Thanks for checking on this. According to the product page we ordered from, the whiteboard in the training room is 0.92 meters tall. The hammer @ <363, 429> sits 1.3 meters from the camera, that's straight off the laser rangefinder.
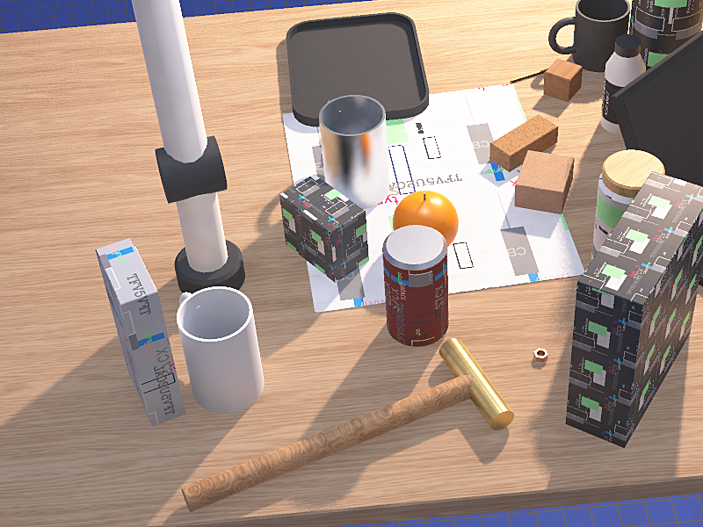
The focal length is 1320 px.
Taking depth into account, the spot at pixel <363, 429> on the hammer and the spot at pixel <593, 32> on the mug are 0.67 meters apart.
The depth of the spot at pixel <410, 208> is 1.46 meters.
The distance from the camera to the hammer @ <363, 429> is 1.3 meters.
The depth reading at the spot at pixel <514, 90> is 1.71 meters.
